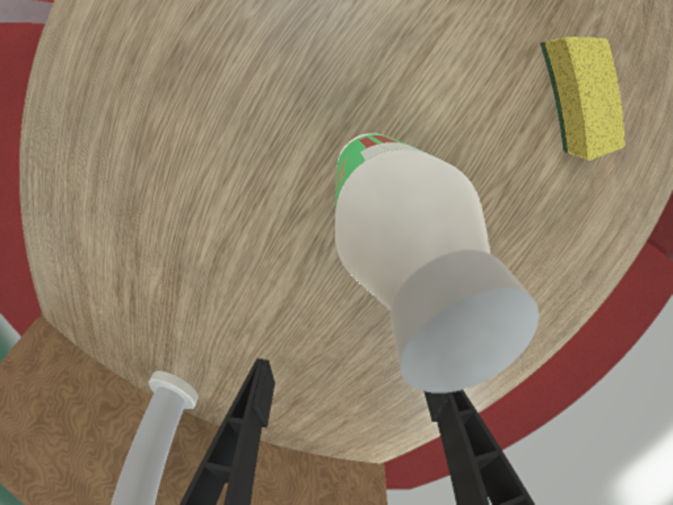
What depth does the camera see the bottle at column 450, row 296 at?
Maybe 40 millimetres.
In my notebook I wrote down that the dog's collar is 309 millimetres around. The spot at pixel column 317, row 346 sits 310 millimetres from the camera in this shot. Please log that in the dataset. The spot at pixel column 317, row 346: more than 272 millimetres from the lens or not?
yes
